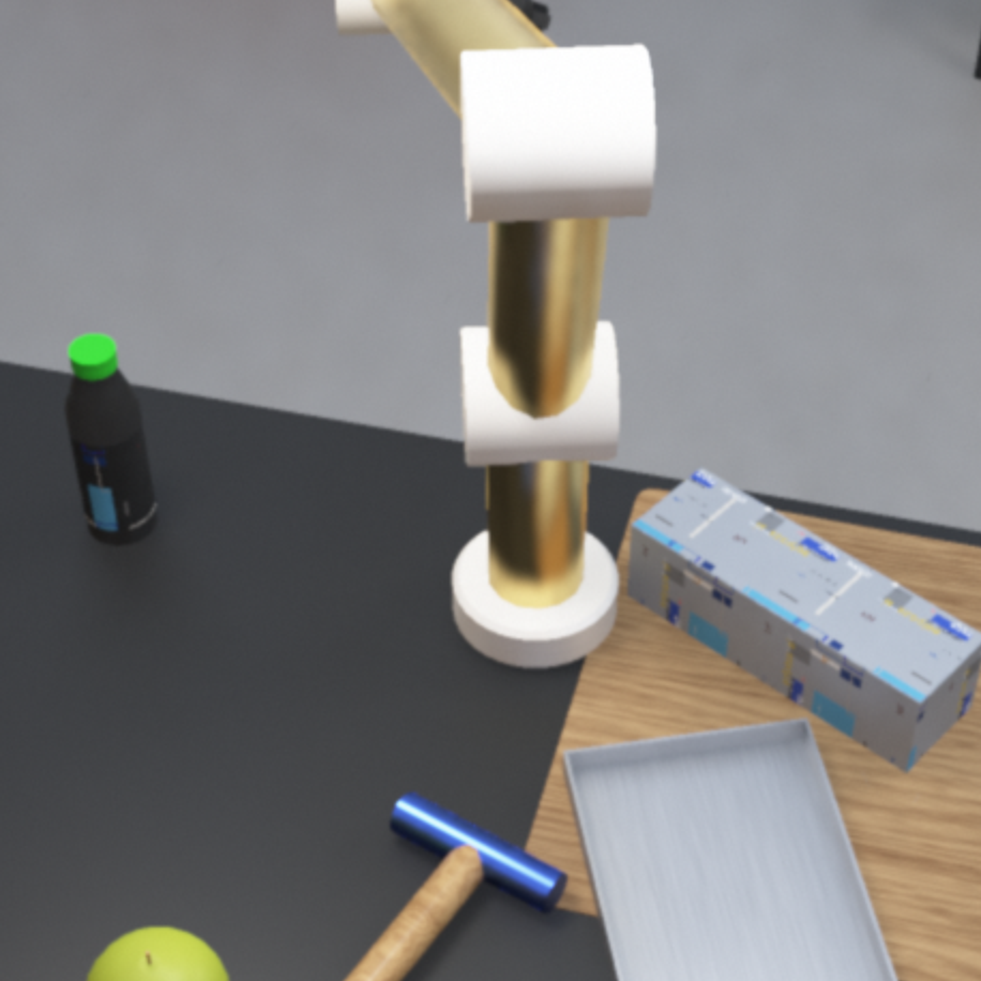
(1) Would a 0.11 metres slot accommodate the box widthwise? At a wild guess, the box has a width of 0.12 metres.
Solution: Yes
